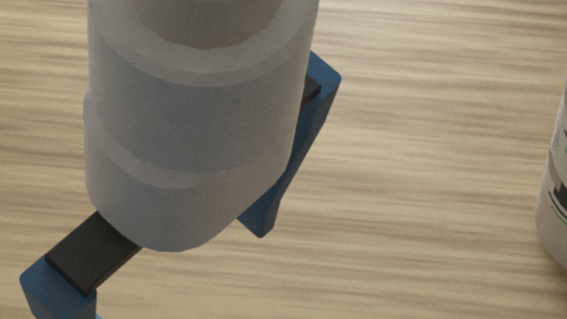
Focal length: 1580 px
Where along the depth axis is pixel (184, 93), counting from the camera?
Approx. 0.469 metres.
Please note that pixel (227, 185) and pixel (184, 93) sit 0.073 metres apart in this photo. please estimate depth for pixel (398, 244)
Approx. 0.977 metres.
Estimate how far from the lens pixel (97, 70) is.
Approx. 0.52 metres.
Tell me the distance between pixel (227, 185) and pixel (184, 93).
0.073 metres.
